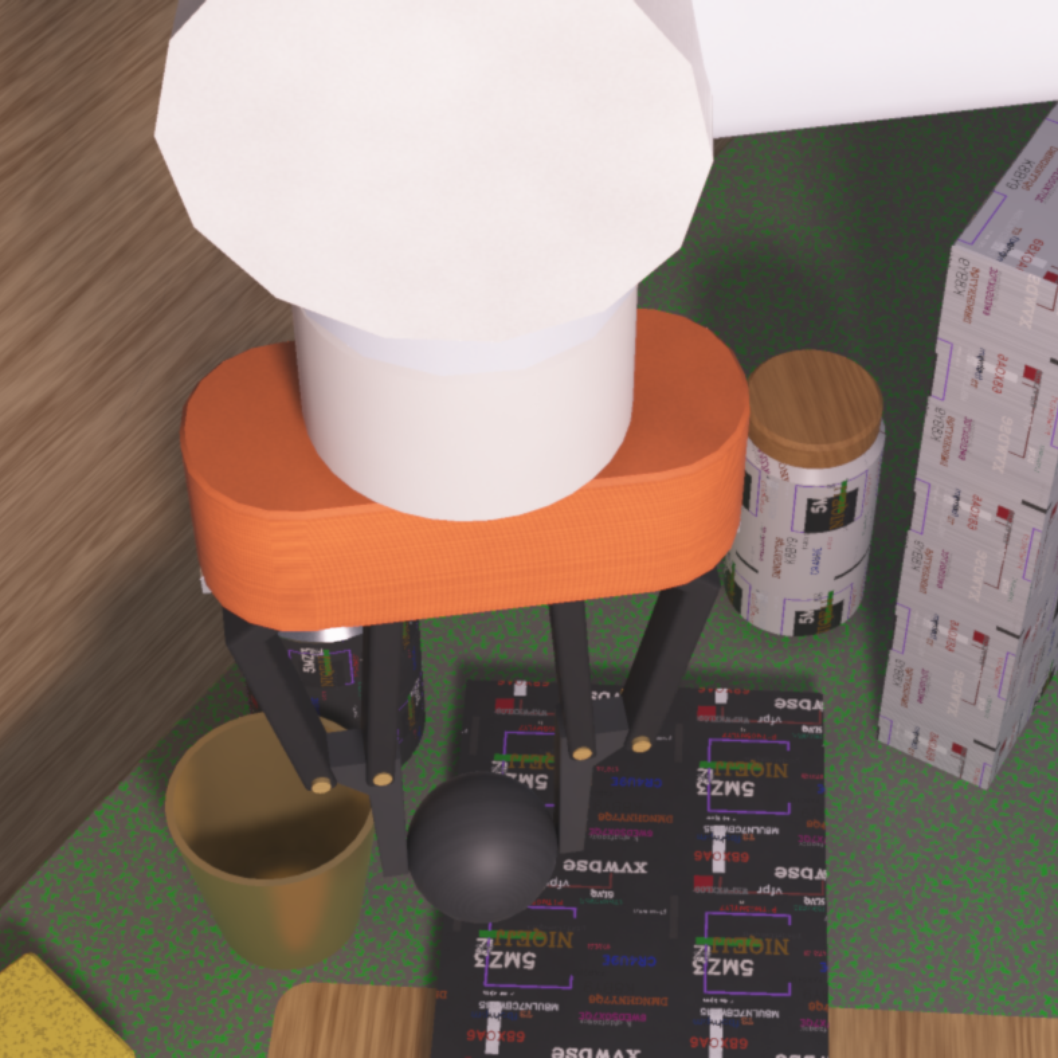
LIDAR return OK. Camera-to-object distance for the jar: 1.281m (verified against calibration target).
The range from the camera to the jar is 1.281m.
